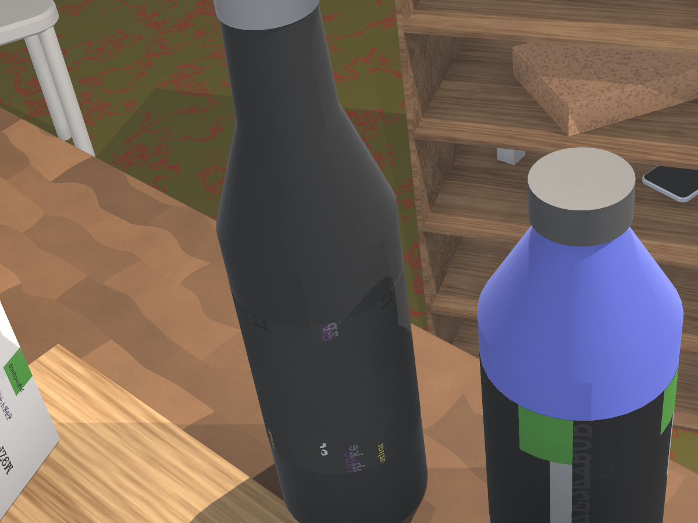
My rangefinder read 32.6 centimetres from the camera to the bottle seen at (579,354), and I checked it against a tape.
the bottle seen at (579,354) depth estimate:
32.6 centimetres
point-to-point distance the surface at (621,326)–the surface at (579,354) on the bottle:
1.5 centimetres
